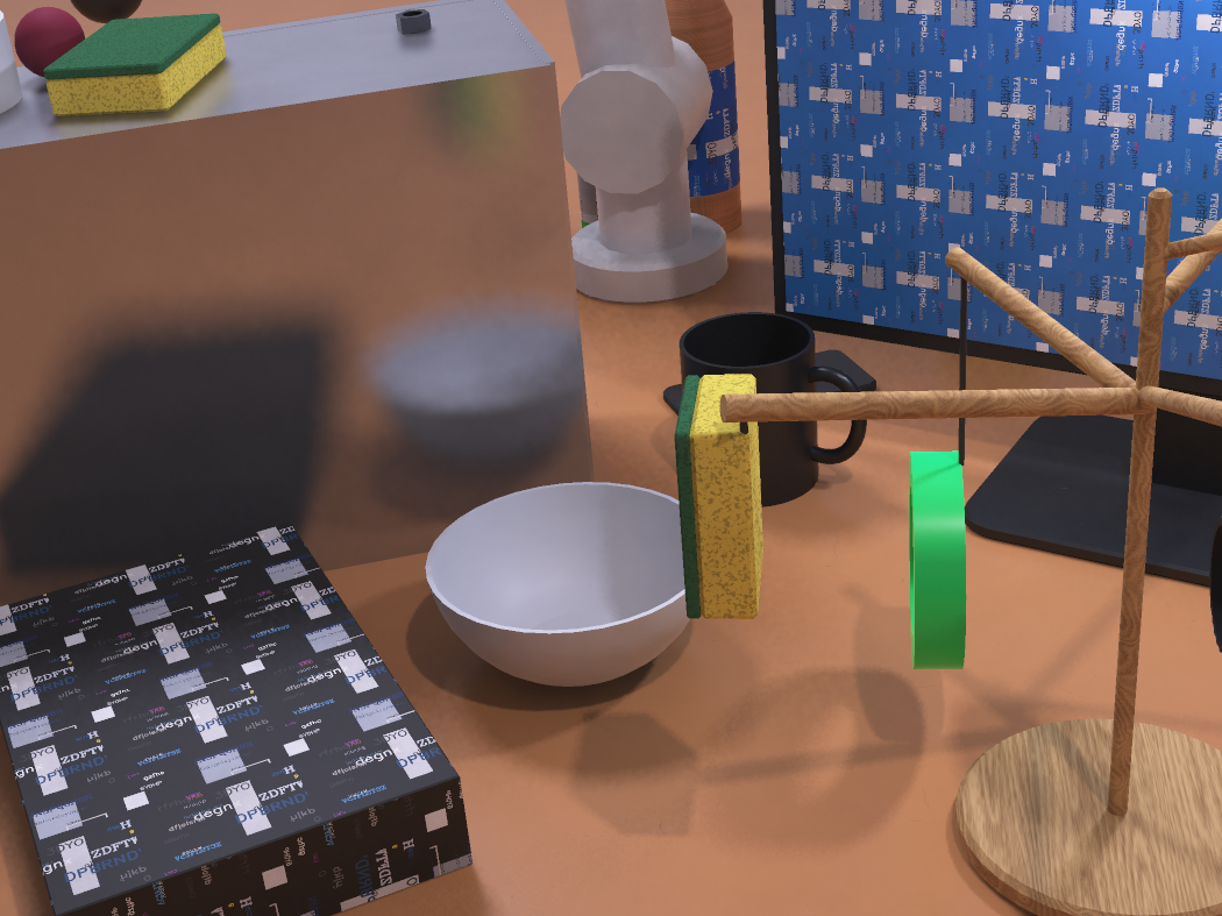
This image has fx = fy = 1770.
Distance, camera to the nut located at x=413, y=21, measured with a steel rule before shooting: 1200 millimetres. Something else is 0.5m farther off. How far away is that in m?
That would be 1.7m.
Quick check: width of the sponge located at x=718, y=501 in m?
Edge to edge, the sponge located at x=718, y=501 spans 0.036m.
